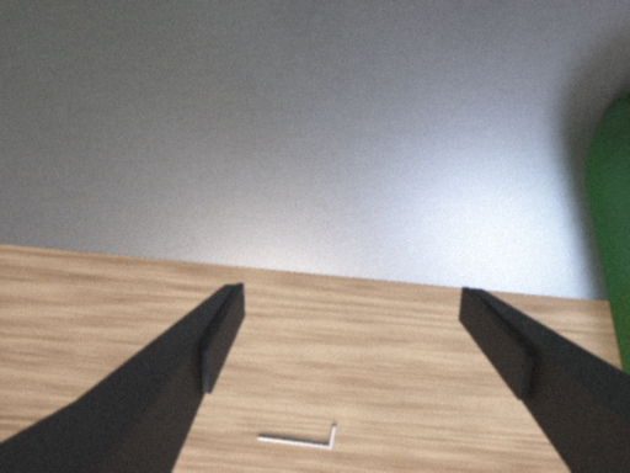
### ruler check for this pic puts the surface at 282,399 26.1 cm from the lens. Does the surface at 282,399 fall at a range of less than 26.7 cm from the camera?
Yep

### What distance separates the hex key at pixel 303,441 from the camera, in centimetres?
Roughly 26.8 cm

